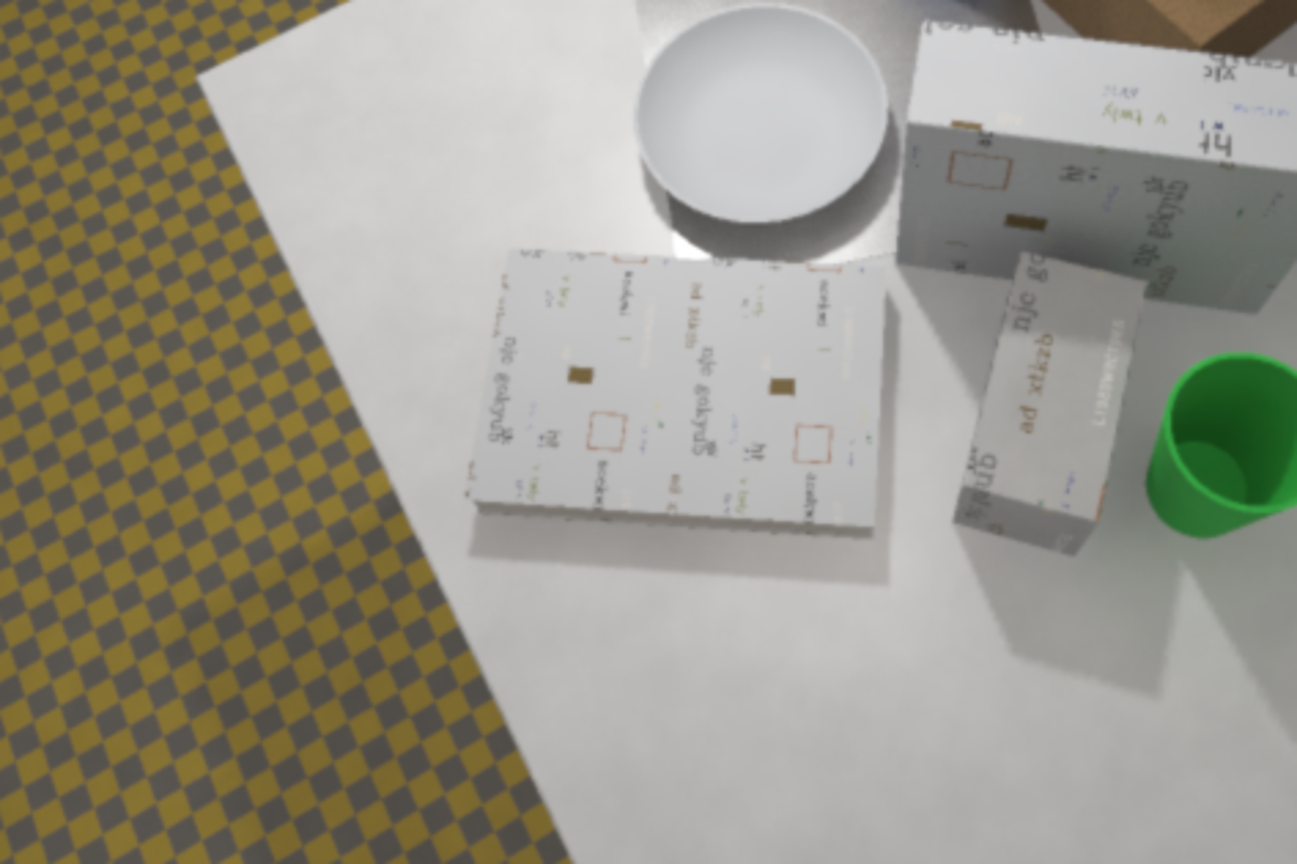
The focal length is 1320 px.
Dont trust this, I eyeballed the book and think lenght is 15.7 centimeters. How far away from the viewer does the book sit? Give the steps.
Real size ~ 22.7 cm
Opposite edges: (486, 377), (877, 403)
Size in the image = sqrt((877 - 486)**2 + (403 - 377)**2) = 392 px
Depth = focal length * real size / size in the image = 1320 * 22.7 / 392 = 76.4 cm
